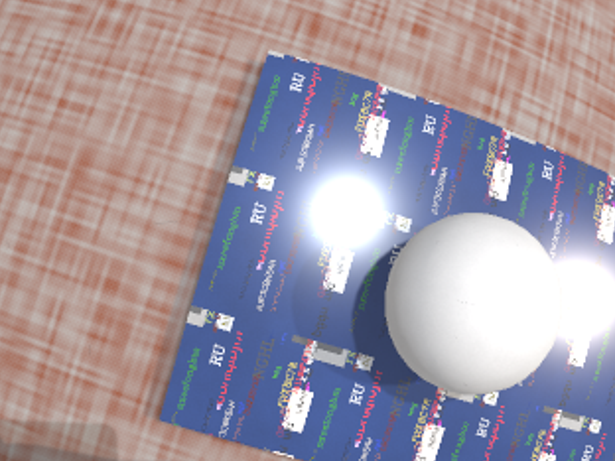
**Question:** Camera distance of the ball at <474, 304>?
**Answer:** ~180 millimetres

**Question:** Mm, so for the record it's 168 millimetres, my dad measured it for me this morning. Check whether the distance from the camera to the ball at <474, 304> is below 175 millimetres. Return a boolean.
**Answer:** true

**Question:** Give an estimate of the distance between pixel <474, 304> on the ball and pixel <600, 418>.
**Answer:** ~119 millimetres

